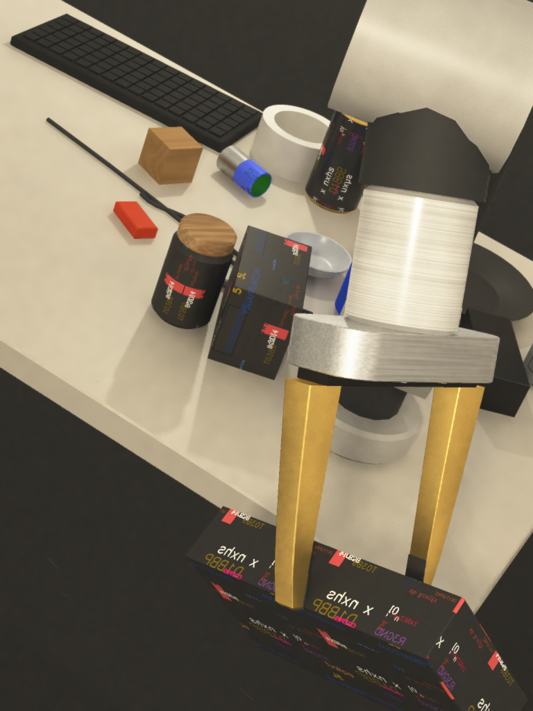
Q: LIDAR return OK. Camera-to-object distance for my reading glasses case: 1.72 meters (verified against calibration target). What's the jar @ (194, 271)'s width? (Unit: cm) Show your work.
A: Depth ≈ 141.3 cm
Edge pixels: (165, 261), (223, 281)
Size in pixels = √((223 − 165)² + (281 − 261)²) = 61 px
Focal length ≈ 1490 px
Physical size = depth × size in pixels ÷ focal length = 141.3 × 61 ÷ 1490 = 5.8 cm
